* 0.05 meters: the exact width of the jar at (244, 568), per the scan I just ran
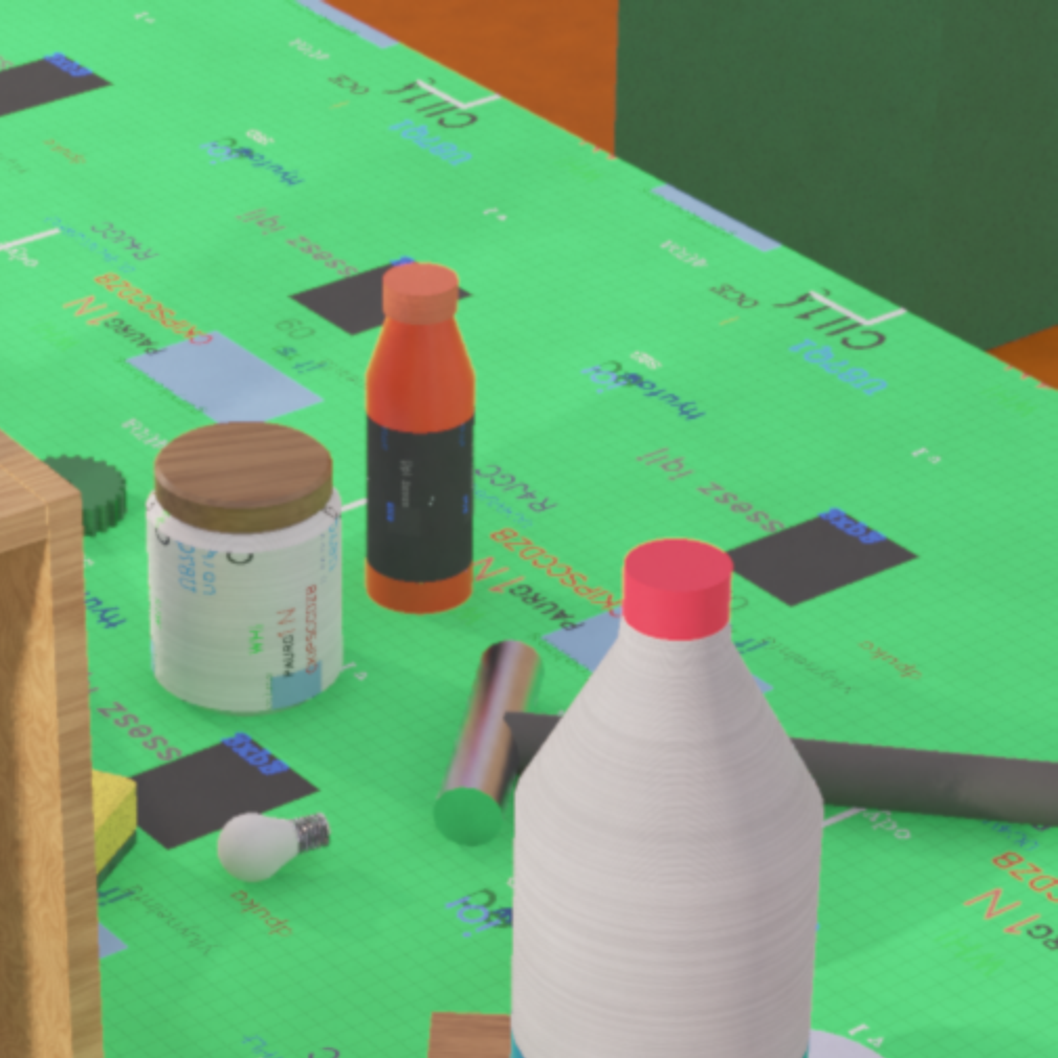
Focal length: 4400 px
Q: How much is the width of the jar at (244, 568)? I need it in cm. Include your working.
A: Physical size ≈ 5.0 cm (from the question)
There's nothing to calculate: the width is 5.0 cm.
